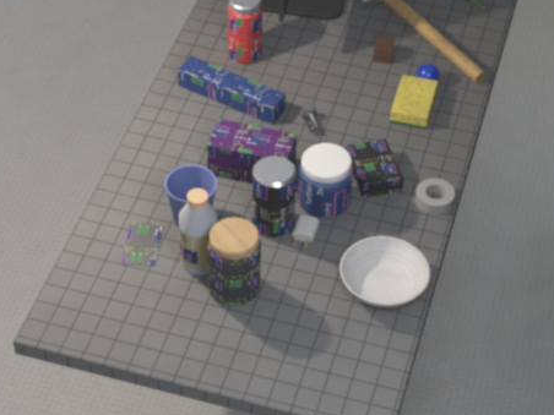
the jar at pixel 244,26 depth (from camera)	8.1 feet.
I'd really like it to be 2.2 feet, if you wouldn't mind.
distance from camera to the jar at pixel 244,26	8.1 feet.
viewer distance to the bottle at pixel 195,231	7 feet.
